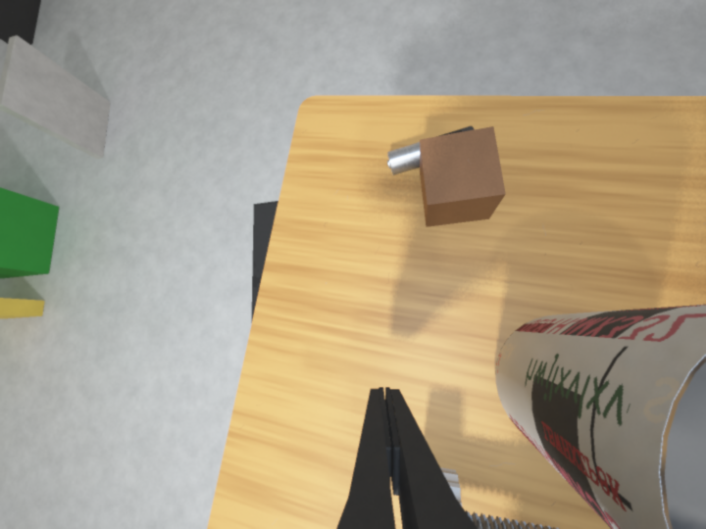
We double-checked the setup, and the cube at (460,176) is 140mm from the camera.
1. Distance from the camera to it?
140mm
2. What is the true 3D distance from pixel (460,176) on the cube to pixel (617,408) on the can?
roughly 106mm
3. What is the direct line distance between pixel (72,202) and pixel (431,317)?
roughly 1749mm
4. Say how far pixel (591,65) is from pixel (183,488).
roughly 1884mm
